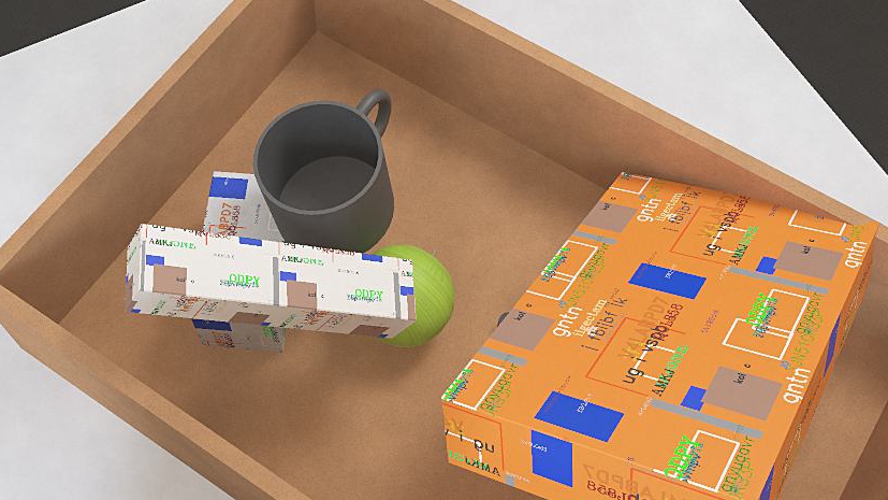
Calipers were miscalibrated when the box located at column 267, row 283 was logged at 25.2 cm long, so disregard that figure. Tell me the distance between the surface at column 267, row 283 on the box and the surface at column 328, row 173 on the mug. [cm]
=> ~15.5 centimeters
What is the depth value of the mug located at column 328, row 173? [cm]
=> About 81.1 centimeters from the camera.
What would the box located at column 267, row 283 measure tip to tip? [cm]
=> close to 19.4 centimeters
